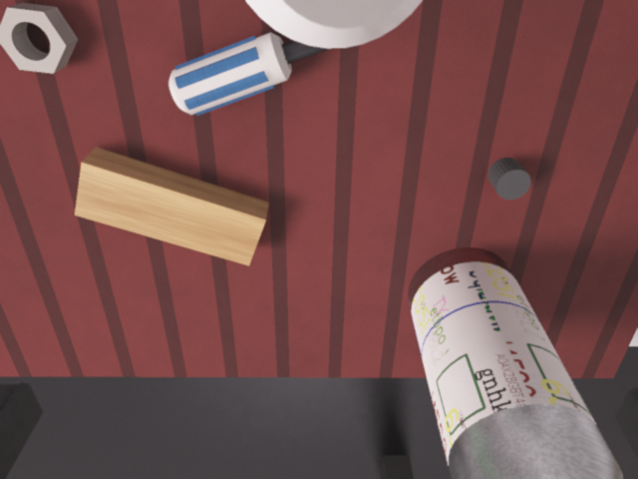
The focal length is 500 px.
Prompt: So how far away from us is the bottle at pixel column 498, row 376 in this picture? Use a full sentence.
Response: The depth of the bottle at pixel column 498, row 376 is 0.215m.

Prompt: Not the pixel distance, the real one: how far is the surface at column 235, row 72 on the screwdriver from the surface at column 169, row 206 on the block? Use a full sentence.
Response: The direct distance between the surface at column 235, row 72 on the screwdriver and the surface at column 169, row 206 on the block works out to 0.079m.

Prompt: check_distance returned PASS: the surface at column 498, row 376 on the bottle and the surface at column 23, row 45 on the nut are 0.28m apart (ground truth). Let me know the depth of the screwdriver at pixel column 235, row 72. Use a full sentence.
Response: The distance between the lens and the screwdriver at pixel column 235, row 72 is 0.238m.

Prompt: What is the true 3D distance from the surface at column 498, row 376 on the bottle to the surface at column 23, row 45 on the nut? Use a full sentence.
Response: The vector from the surface at column 498, row 376 on the bottle to the surface at column 23, row 45 on the nut has a length of 0.28m.

